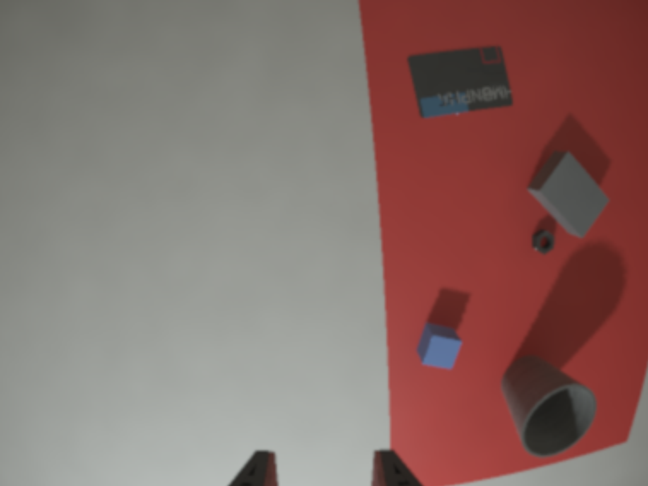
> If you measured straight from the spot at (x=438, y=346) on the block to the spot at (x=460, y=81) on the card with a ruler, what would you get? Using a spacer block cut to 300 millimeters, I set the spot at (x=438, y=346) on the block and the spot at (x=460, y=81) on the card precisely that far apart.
You said it's 300 millimeters.
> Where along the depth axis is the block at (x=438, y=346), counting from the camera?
454 millimeters from the camera.
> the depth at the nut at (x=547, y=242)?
It's 462 millimeters away.
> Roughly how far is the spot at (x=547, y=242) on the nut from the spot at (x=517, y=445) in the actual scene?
312 millimeters
